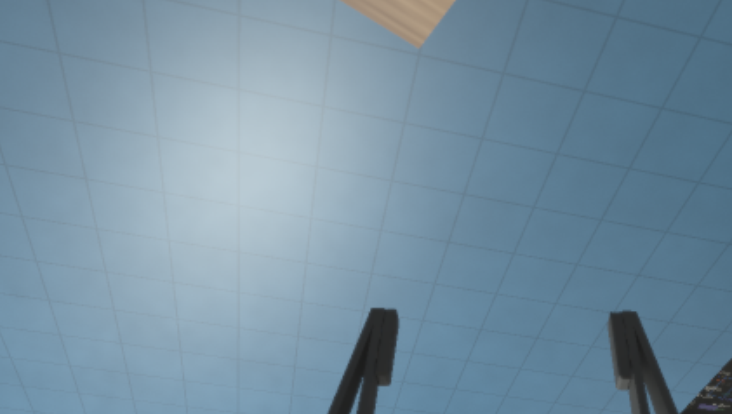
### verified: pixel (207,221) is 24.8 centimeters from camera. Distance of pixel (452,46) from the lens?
17.9 centimeters

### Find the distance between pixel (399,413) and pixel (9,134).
21.4 centimeters

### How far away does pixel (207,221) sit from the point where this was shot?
24.8 centimeters

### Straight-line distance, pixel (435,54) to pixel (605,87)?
5.3 centimeters

